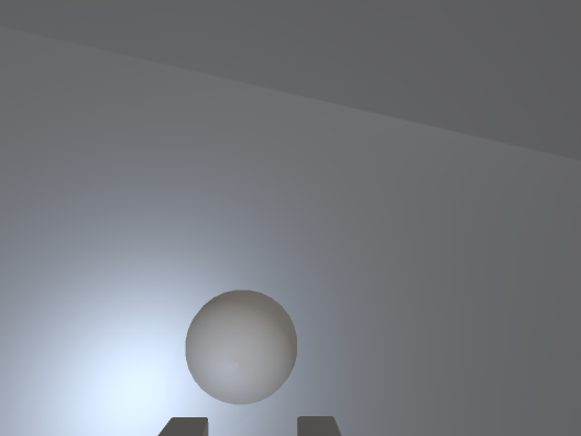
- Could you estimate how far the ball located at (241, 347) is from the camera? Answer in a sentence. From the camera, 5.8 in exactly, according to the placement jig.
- No need to estimate: it's 5.8 in.
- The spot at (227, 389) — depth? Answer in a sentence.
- The depth is 5.9 in.
